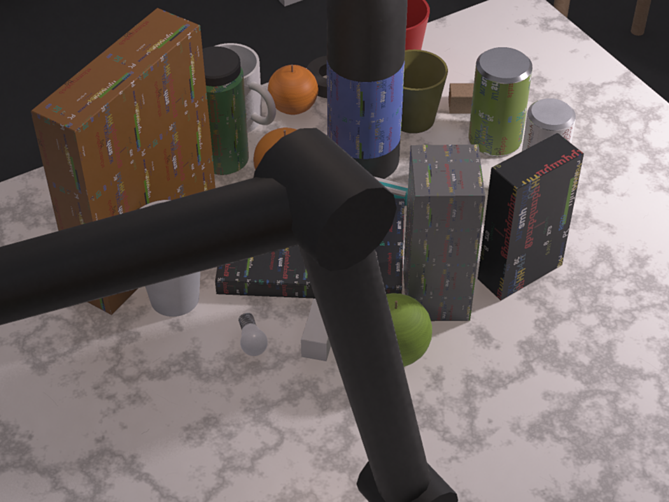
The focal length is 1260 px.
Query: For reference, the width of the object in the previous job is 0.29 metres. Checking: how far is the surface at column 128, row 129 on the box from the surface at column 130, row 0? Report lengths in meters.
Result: 1.66 metres
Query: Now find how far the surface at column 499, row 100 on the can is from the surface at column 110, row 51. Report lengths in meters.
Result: 0.47 metres
